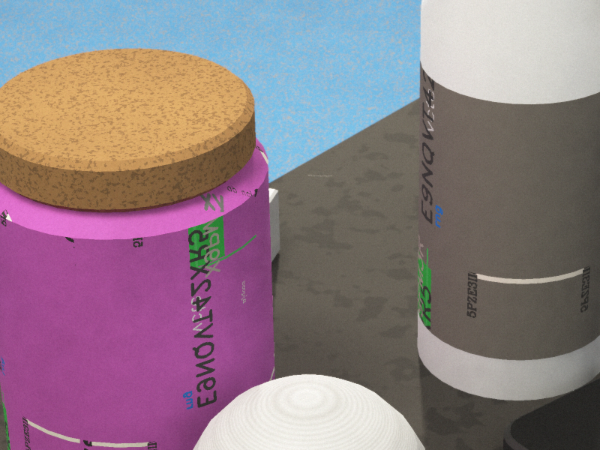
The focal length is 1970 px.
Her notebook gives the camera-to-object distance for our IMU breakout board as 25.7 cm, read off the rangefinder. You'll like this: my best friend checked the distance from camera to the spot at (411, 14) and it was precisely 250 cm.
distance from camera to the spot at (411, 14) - 250 cm
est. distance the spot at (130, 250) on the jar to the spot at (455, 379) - 15.5 cm
